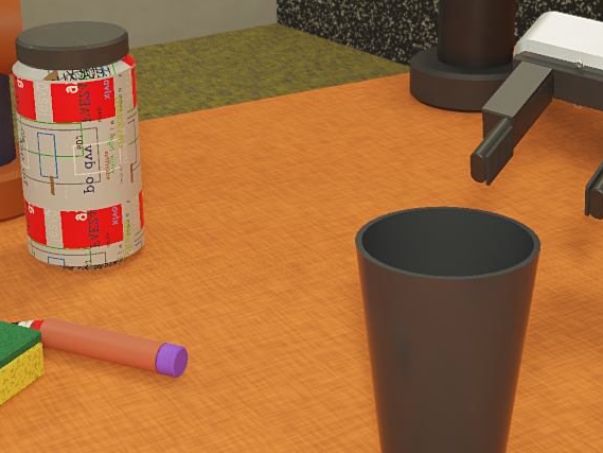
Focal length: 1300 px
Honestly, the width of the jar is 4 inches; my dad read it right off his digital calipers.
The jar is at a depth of 43 inches.
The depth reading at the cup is 30 inches.
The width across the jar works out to 4 inches.
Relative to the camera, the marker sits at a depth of 38 inches.
